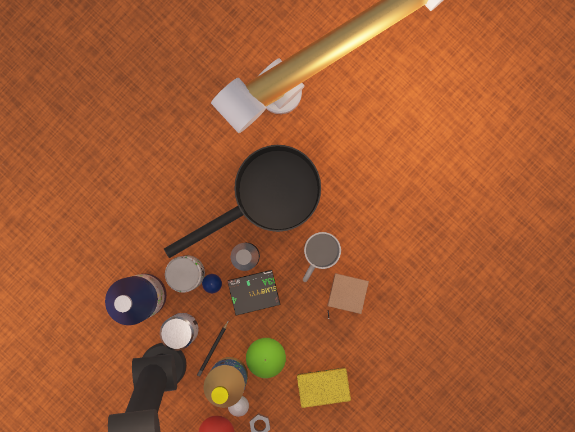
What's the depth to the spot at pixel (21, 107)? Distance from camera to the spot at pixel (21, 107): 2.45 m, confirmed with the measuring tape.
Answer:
2.45 m
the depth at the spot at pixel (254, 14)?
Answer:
2.45 m
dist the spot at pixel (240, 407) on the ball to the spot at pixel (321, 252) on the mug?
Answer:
0.35 m
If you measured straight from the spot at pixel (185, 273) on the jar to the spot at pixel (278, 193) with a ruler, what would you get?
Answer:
0.27 m
